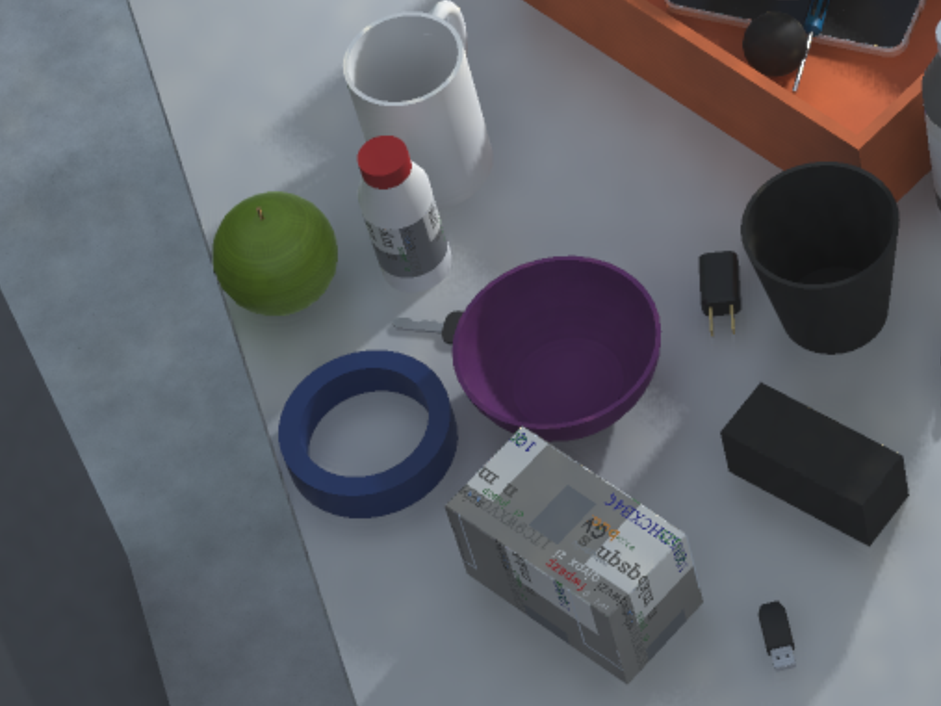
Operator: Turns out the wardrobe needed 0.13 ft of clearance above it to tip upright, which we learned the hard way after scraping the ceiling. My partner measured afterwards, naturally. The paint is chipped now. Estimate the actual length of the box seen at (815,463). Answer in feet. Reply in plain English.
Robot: The overall length of the box seen at (815,463) works out to 0.3 ft.
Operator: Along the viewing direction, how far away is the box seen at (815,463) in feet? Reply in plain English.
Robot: Seen from the camera, the box seen at (815,463) lies at a depth of 6.6 ft.
